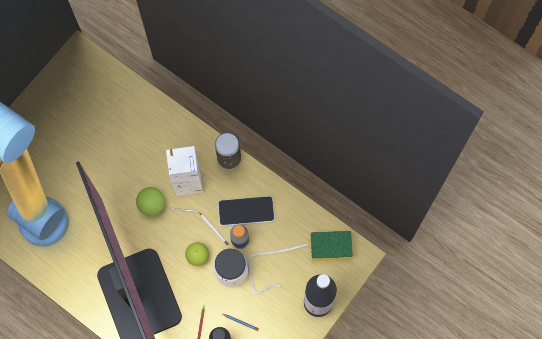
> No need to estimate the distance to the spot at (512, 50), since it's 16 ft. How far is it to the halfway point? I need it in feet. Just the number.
8
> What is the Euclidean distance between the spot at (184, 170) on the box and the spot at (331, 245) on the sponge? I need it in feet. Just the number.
2
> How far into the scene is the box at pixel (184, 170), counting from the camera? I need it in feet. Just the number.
11.3
